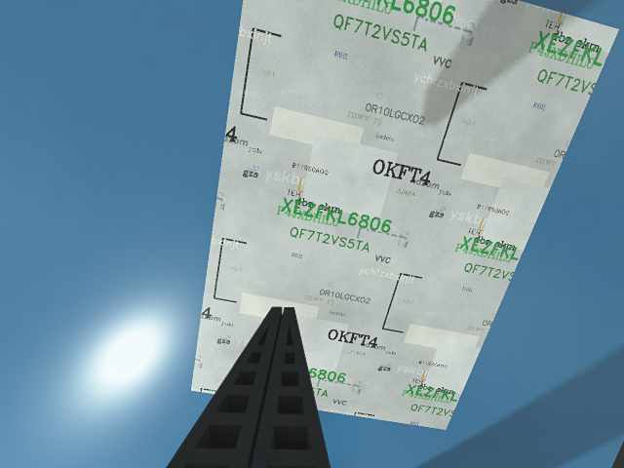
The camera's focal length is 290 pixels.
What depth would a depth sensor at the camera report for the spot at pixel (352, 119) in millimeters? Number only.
176
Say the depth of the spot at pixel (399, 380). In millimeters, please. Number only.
229
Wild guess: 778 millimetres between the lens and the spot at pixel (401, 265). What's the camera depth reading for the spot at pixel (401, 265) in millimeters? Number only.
203
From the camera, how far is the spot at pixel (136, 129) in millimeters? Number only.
175
